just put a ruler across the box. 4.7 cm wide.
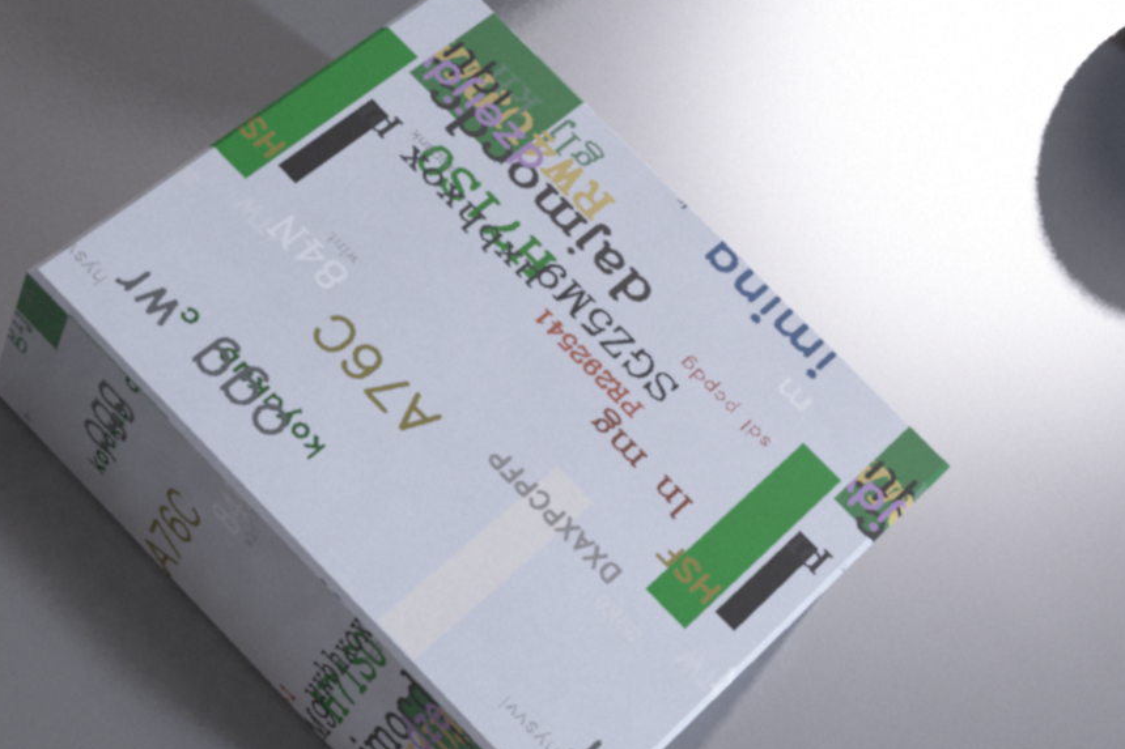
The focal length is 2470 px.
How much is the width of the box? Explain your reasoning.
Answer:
Actual size = 4.7 cm, as given
There's nothing to calculate: the width is 4.7 cm.
